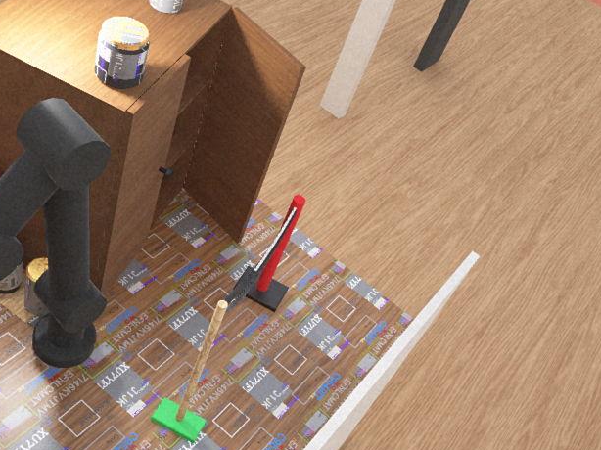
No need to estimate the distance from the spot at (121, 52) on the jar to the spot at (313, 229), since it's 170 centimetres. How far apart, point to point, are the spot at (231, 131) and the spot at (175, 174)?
approximately 27 centimetres

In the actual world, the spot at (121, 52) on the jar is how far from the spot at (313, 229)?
170 centimetres

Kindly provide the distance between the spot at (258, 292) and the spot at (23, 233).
approximately 54 centimetres

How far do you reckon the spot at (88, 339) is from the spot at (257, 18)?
approximately 255 centimetres

